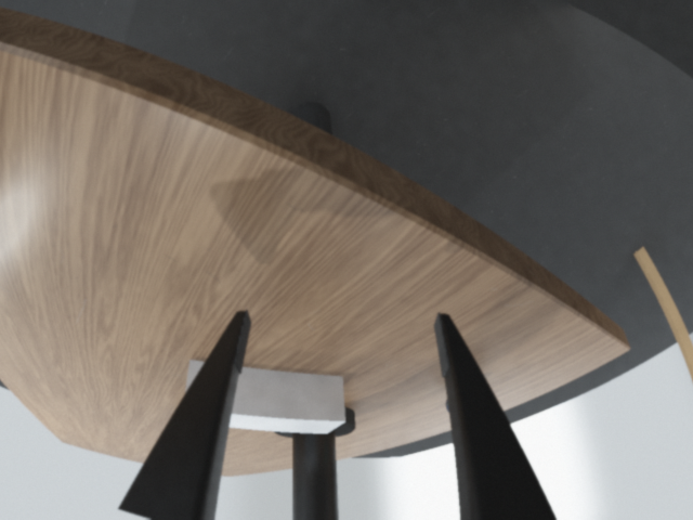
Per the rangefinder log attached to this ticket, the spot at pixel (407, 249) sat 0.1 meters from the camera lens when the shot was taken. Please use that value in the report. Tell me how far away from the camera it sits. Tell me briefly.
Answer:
0.1 meters from the camera.
